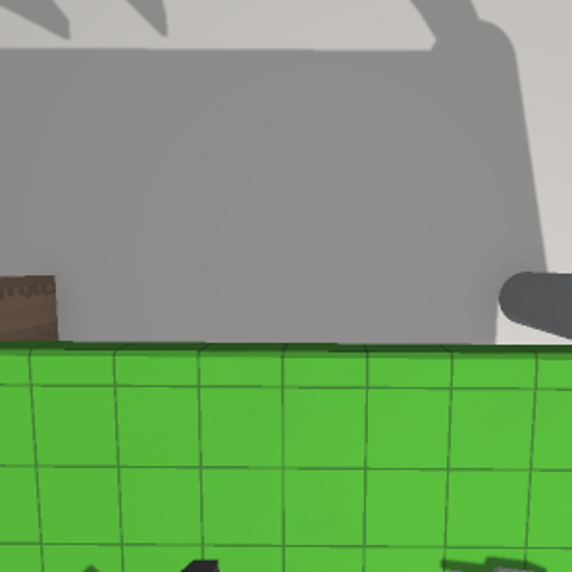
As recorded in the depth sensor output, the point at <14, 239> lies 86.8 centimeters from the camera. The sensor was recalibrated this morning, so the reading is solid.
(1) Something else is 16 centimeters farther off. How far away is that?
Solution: 102.8 centimeters
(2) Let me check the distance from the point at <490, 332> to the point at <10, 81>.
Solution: 69.8 centimeters
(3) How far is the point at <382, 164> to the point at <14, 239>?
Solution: 49.2 centimeters
